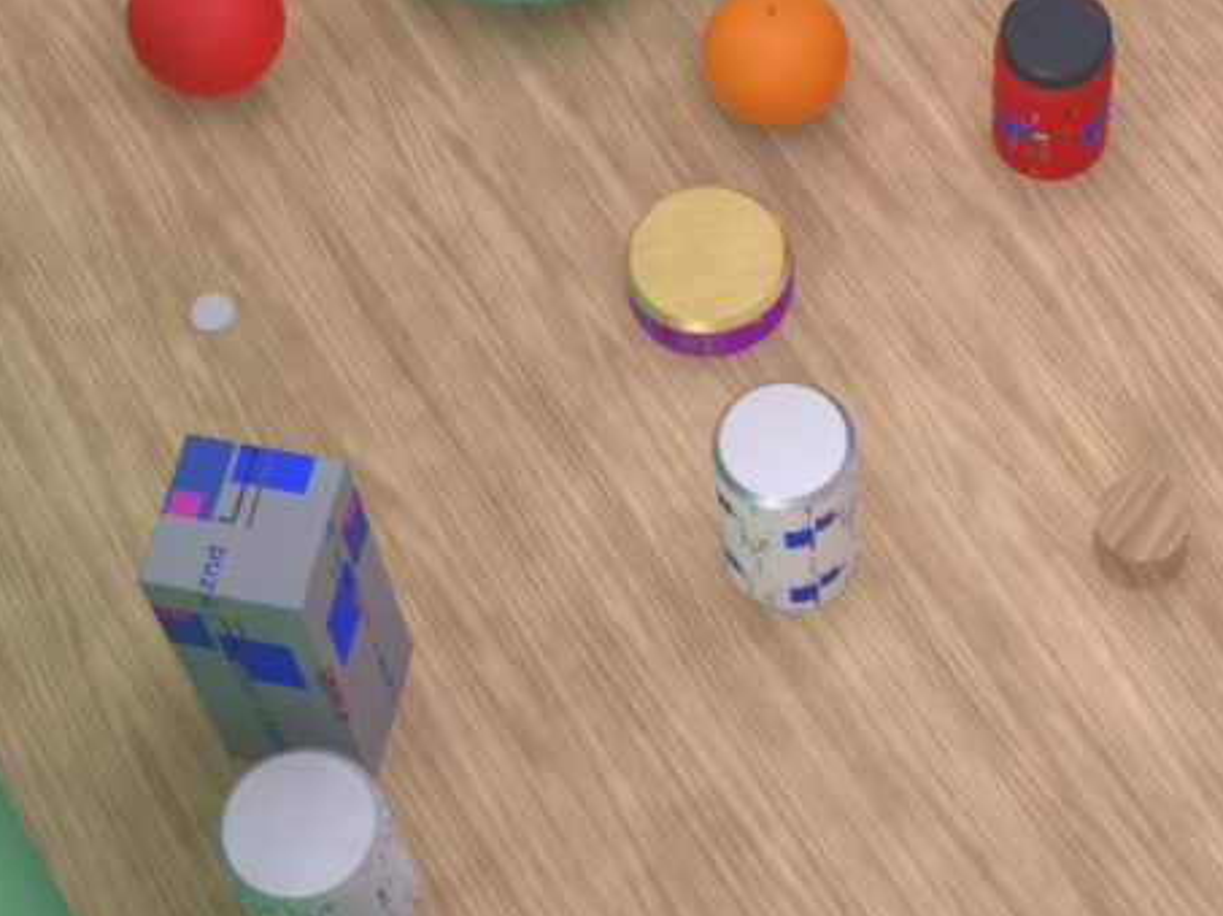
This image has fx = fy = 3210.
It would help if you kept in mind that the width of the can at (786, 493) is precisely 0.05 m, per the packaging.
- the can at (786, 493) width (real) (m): 0.05
